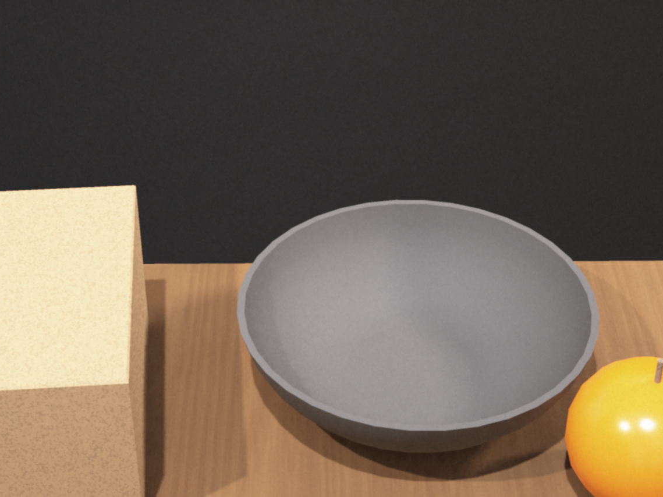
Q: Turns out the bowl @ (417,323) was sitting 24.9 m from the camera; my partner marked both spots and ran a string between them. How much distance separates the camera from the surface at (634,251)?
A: Approximately 39.7 inches.
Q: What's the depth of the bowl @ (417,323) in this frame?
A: It looks closer to 24.9 inches, so I'd double-check that 24.9 m.
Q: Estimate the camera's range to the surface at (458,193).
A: Close to 38.5 inches.
